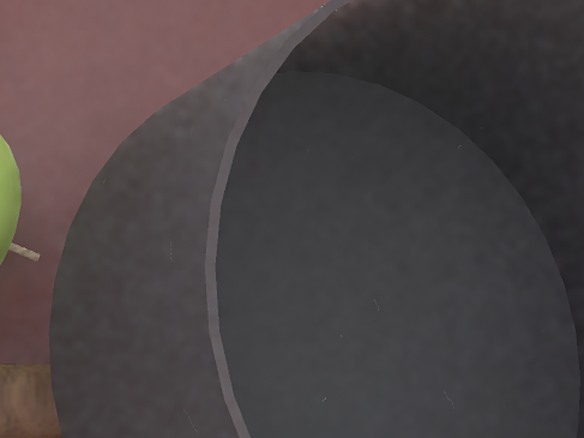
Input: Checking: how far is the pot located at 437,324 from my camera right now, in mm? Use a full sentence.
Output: In camera coordinates, the pot located at 437,324 has a depth of 756 millimetres.
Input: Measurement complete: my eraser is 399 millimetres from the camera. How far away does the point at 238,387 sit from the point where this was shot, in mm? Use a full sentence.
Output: The point at 238,387 sits 717 millimetres from the camera.
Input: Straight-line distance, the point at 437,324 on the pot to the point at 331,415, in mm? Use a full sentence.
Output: In the real scene, the point at 437,324 on the pot and the point at 331,415 are separated by 51 millimetres, point to point.
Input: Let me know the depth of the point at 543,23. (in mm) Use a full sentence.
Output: The distance from the camera to the point at 543,23 is 697 millimetres.
